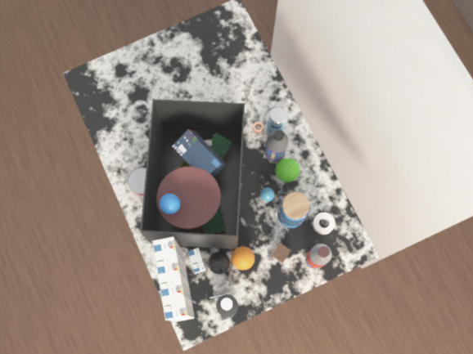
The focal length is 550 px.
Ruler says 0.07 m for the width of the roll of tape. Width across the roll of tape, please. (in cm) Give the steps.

Physical span = 7.0 cm (from the question)
No estimate is needed, so the answer is 7.0 cm.
